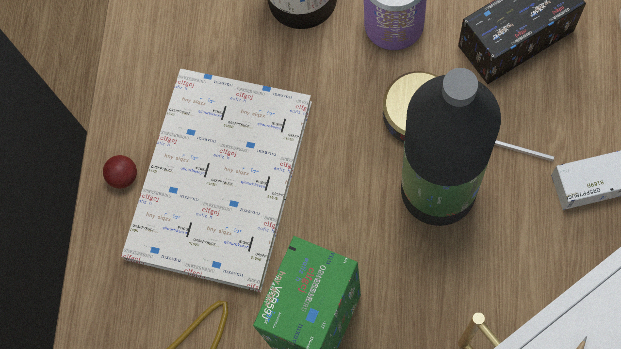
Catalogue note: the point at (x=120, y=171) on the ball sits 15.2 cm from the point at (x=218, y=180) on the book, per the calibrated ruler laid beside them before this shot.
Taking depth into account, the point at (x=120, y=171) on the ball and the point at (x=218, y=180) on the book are 15.2 cm apart.
